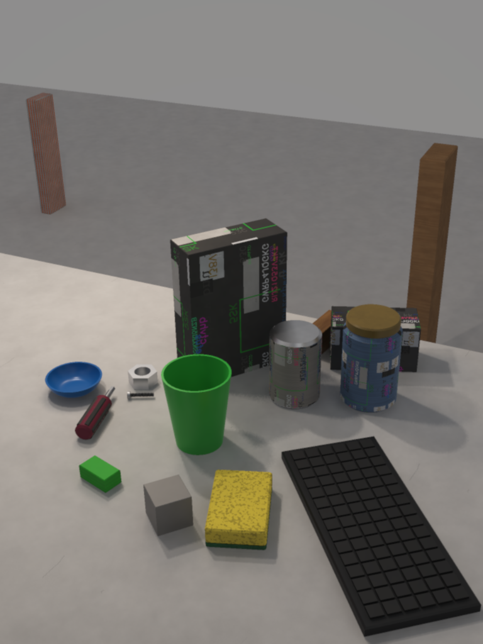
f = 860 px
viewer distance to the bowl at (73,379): 129.7 cm.
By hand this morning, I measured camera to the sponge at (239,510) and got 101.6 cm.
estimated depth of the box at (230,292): 124.7 cm.
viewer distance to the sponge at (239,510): 101.6 cm.
